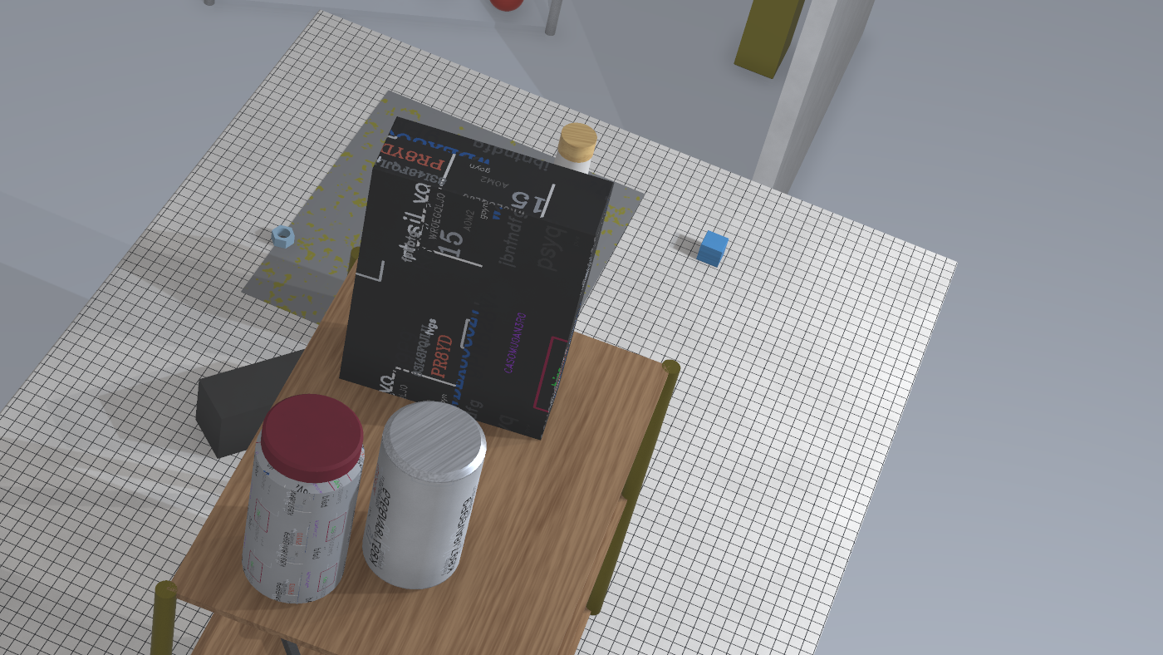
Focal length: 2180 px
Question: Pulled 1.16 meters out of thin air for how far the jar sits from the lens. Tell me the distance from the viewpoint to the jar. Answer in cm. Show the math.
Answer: Actual size: about 6.5 cm
Edge pixels: (250, 490), (354, 507)
Size in the image = sqrt((354 - 250)^2 + (507 - 490)^2) = 105 px
Depth = focal length * actual size / size in the image = 2180 * 6.5 / 105 = 135.0 cm
